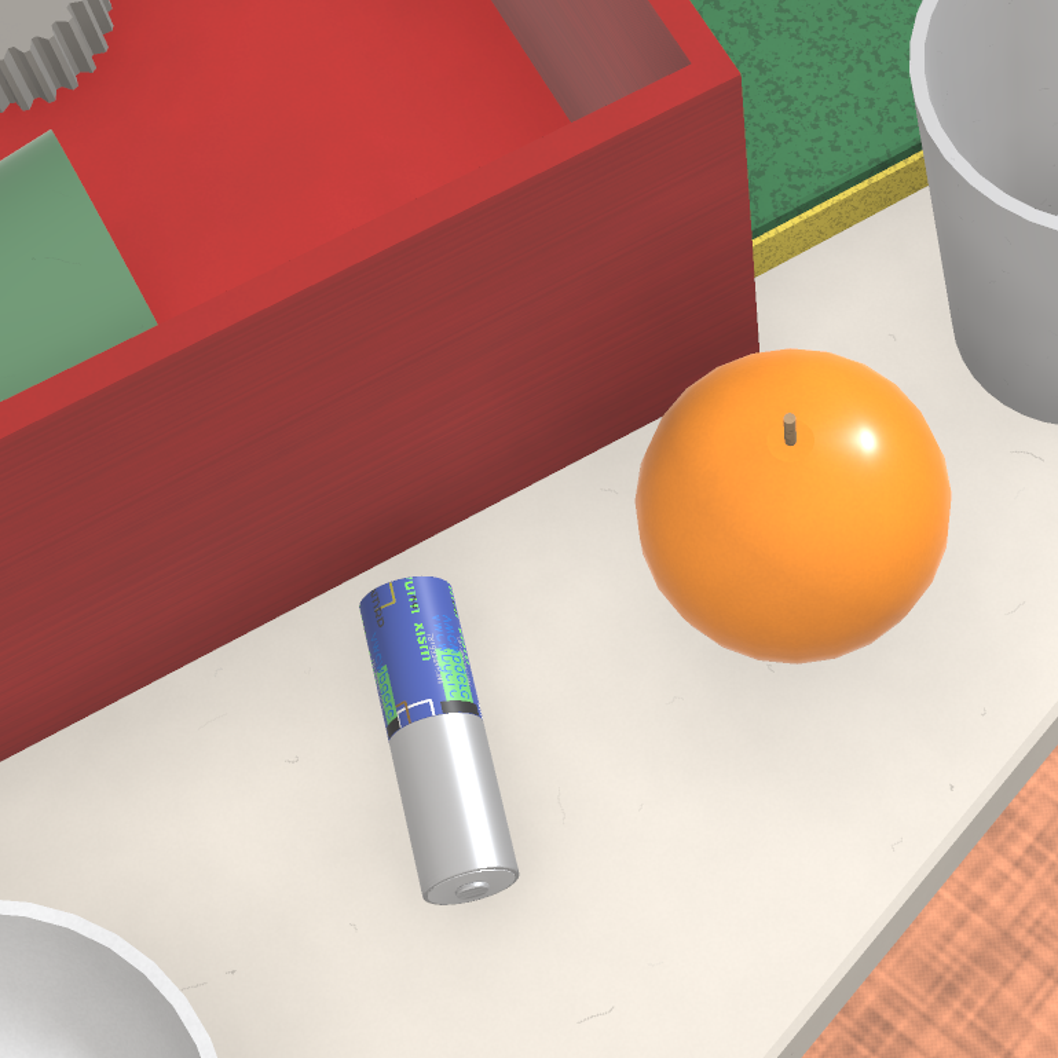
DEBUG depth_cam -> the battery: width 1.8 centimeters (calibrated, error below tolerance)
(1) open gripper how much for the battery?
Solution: 1.8 centimeters.
